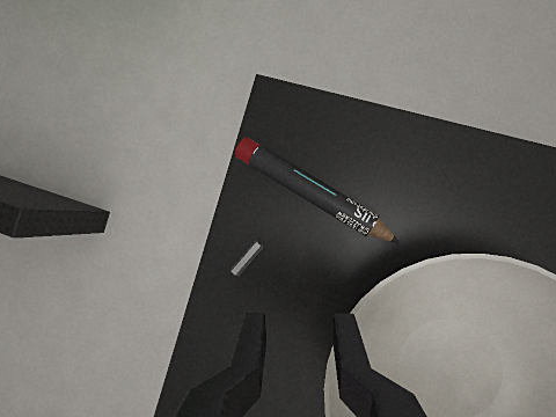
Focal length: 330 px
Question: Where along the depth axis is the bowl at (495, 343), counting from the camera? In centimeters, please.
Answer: 23.9 cm.

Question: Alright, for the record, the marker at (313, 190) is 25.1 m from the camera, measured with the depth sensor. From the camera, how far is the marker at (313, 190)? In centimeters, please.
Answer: I think there's been a mix-up: it looks like 25.1 cm, not 25.1 m.

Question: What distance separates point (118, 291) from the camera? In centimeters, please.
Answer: 132.9 cm.

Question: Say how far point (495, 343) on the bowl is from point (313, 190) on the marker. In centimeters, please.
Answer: 17.5 cm.

